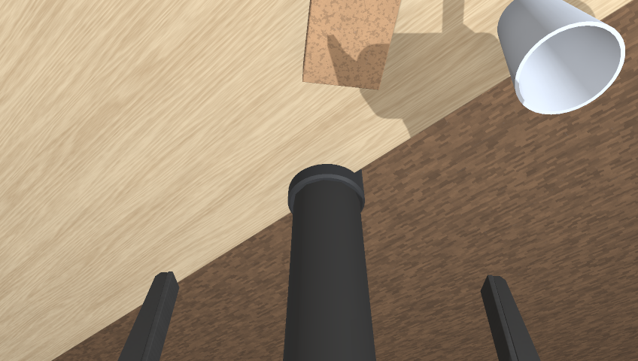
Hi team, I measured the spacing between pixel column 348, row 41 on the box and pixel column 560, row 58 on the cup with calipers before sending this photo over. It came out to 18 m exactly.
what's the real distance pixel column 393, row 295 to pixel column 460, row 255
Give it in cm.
37.9 centimetres
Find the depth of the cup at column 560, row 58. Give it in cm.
38.6 centimetres
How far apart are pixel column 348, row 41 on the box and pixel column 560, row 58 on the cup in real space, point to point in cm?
It looks closer to 18.2 centimetres, so I'd double-check that 18 m.
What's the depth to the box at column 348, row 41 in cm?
37.2 centimetres
